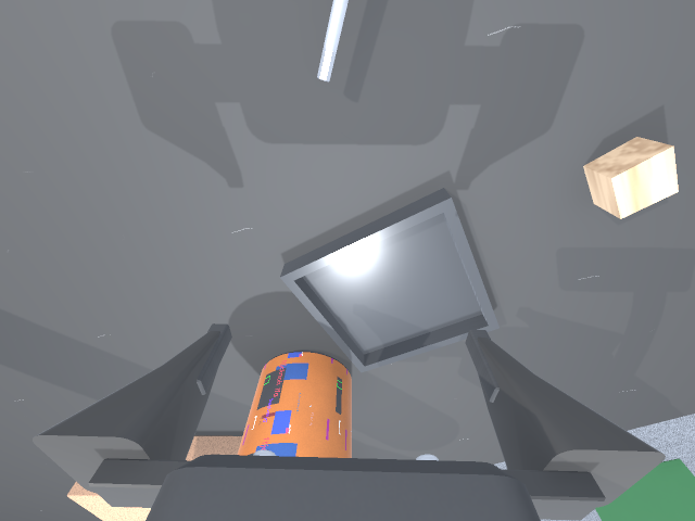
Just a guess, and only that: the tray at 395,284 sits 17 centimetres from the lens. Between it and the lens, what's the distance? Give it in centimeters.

18 centimetres

